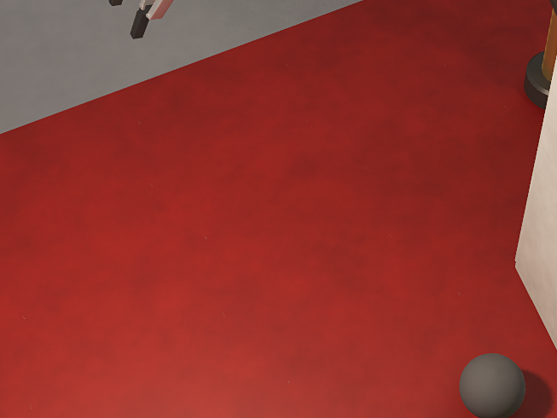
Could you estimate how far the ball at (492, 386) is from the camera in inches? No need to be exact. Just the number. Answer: 35
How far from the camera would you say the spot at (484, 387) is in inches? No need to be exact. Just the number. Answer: 35
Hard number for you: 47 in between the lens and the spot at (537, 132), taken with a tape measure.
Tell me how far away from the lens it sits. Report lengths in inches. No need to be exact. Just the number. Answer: 47
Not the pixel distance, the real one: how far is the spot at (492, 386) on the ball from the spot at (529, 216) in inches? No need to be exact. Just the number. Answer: 8
